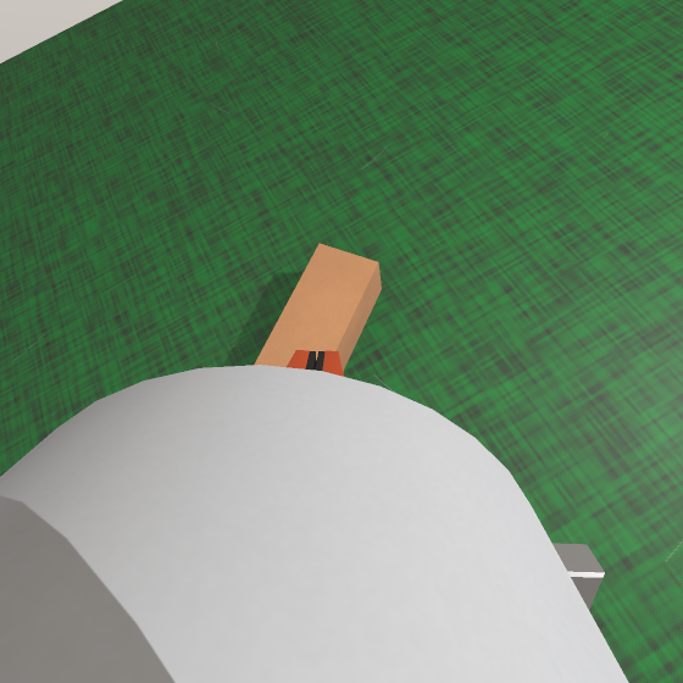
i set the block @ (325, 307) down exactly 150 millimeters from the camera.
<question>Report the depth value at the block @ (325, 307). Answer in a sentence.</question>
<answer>In camera coordinates, the block @ (325, 307) has a depth of 150 millimeters.</answer>
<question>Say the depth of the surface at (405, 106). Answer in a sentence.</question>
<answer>Seen from the camera, the surface at (405, 106) lies at a depth of 210 millimeters.</answer>
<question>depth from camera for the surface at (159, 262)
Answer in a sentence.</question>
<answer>The surface at (159, 262) is at a depth of 199 millimeters.</answer>
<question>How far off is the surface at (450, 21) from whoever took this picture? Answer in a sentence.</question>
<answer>In camera coordinates, the surface at (450, 21) has a depth of 228 millimeters.</answer>
